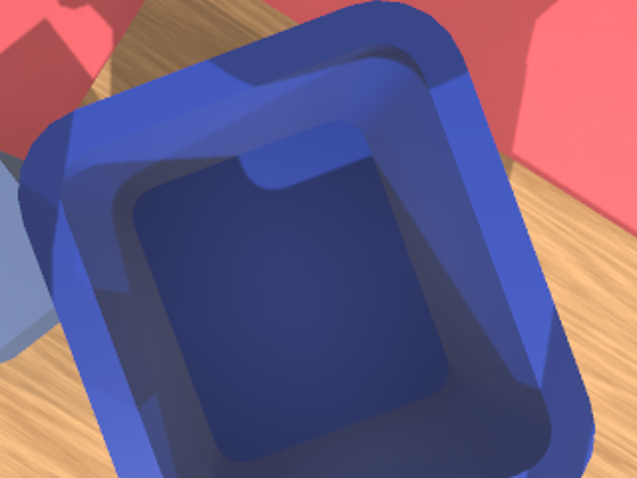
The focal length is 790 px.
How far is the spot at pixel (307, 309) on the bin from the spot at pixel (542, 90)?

about 9.5 centimeters

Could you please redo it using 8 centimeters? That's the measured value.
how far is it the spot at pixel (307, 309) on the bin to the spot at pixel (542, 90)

8 centimeters

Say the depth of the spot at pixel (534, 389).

about 12.9 centimeters

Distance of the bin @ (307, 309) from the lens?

about 19.3 centimeters

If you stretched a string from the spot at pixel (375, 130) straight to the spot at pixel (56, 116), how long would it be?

about 8 centimeters

